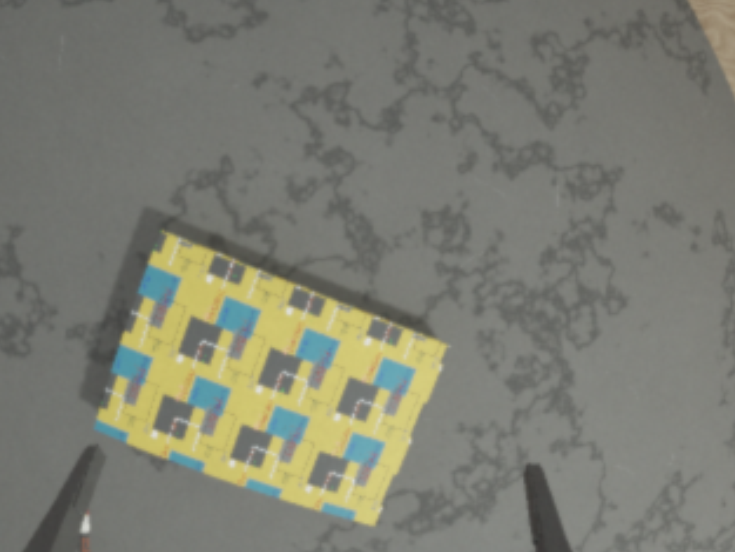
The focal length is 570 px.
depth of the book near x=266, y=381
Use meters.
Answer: About 0.393 m
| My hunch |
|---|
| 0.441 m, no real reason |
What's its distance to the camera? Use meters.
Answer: About 0.393 m
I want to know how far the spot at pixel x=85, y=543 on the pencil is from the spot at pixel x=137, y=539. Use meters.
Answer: About 0.045 m
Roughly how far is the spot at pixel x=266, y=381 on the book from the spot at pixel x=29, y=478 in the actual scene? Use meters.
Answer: About 0.226 m
